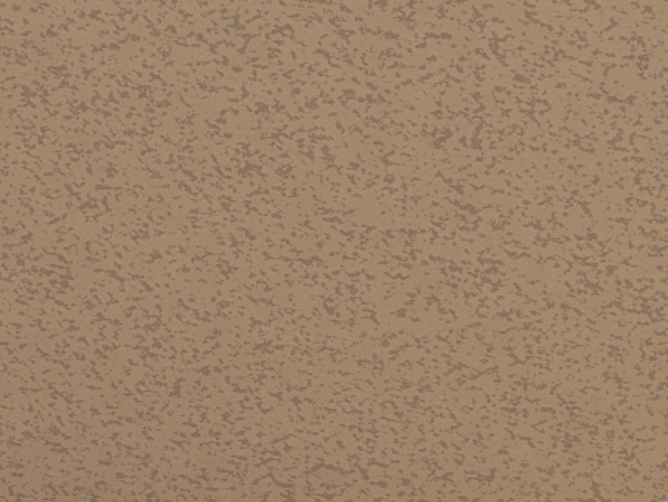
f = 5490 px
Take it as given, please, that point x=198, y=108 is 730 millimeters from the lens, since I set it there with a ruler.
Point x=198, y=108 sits 730 millimeters from the camera.
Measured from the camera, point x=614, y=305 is 743 millimeters away.
